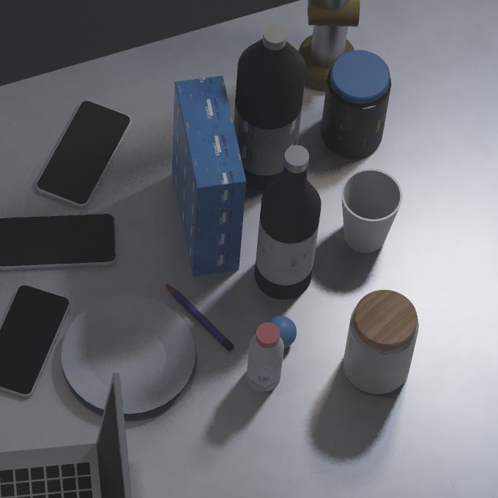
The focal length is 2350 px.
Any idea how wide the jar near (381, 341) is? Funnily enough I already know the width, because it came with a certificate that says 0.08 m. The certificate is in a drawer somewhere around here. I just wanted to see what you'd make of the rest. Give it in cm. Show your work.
Real size ≈ 8.0 cm (as stated)
Answer: 8.0 cm
